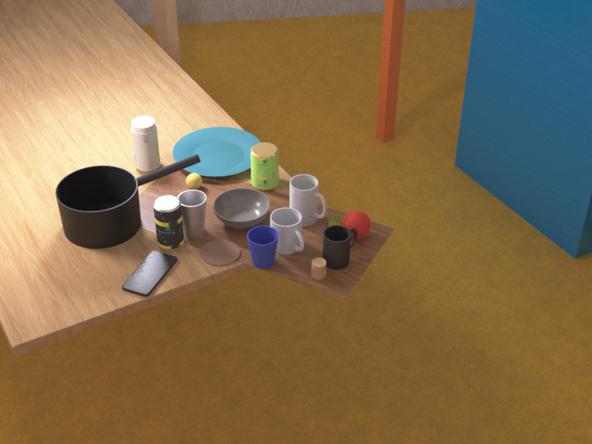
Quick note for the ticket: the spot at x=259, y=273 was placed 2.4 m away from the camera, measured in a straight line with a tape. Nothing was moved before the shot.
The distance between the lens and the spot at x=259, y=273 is 2.4 m.
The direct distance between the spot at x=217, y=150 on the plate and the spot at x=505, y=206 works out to 1.1 m.
